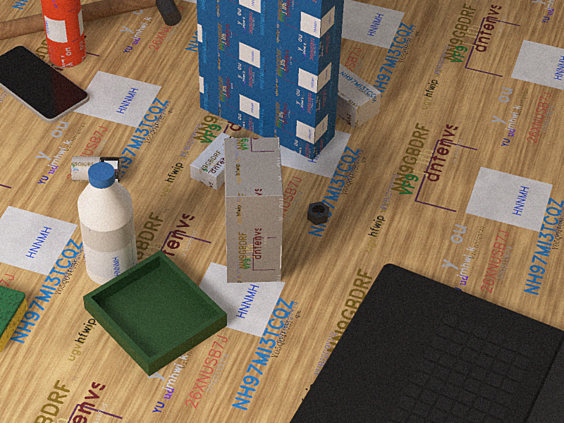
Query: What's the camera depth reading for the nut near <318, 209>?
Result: 1.69 metres
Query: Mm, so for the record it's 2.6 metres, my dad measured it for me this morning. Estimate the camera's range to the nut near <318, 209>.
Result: 2.6 metres
